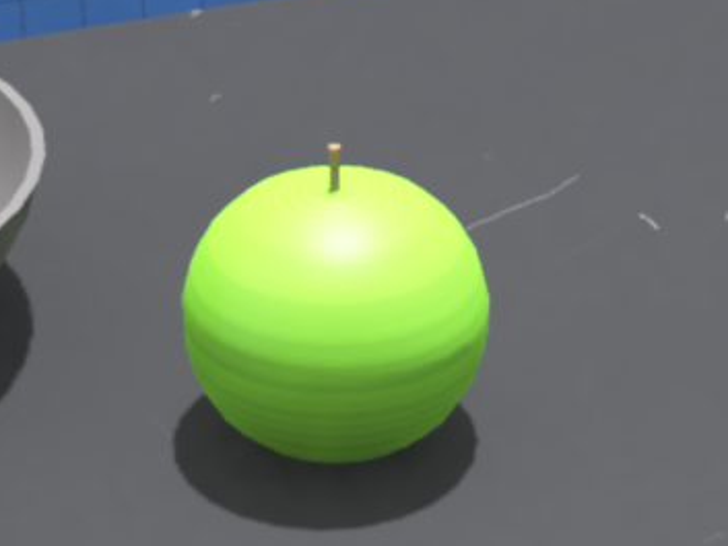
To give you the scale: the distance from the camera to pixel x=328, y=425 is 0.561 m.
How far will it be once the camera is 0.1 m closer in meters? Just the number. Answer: 0.461
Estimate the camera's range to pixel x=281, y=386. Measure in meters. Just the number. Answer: 0.557
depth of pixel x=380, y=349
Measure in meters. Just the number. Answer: 0.553
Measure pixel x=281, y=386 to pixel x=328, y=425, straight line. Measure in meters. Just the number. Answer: 0.015
